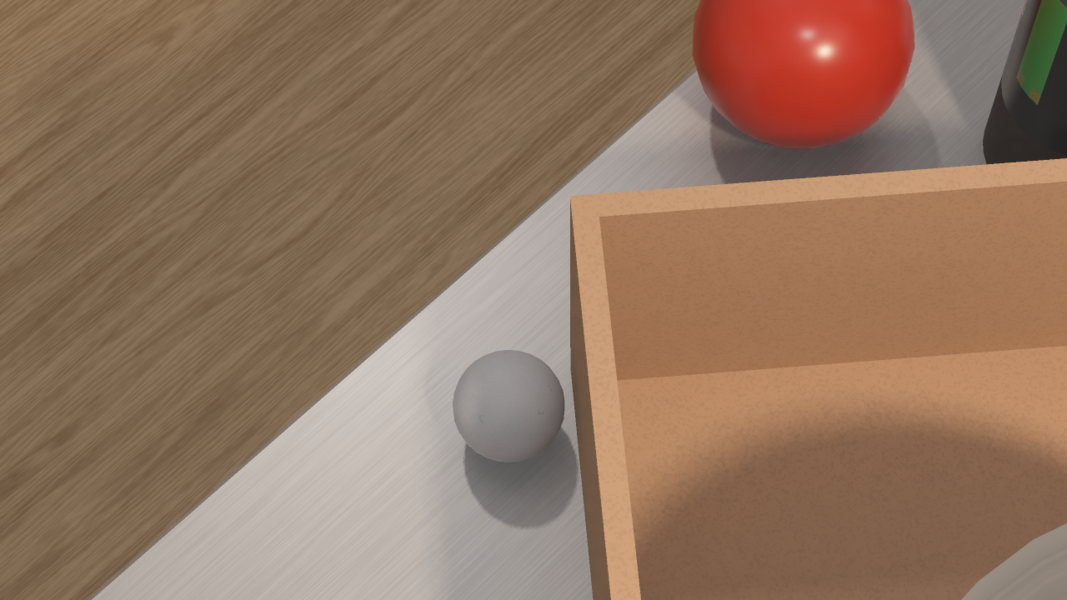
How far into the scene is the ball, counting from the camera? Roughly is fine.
The camera is separated from the ball by 0.7 meters.

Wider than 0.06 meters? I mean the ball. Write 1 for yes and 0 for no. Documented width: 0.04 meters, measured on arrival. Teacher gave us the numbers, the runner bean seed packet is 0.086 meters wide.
0.

